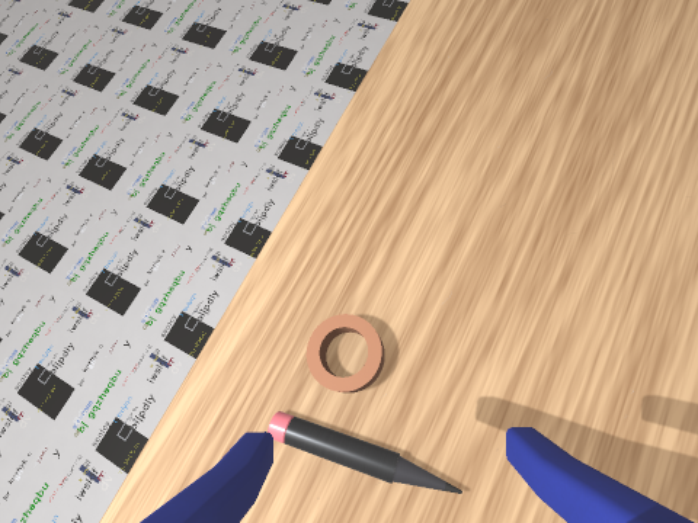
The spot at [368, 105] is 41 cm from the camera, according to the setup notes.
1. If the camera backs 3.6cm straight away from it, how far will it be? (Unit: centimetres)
44.6cm.
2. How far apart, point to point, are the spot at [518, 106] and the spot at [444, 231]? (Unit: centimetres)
About 14.3cm.
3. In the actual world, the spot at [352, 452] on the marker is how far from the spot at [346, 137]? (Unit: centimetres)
About 27.8cm.
